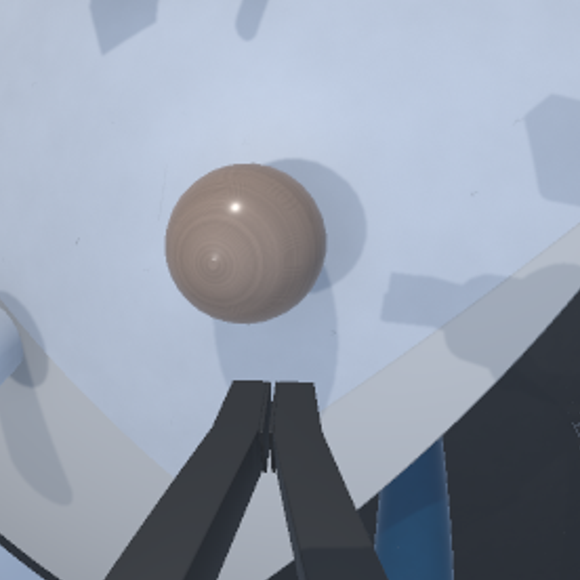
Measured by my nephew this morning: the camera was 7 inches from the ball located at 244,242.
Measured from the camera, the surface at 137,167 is 11 inches away.
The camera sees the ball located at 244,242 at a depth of 7 inches.
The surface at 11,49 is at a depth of 10 inches.
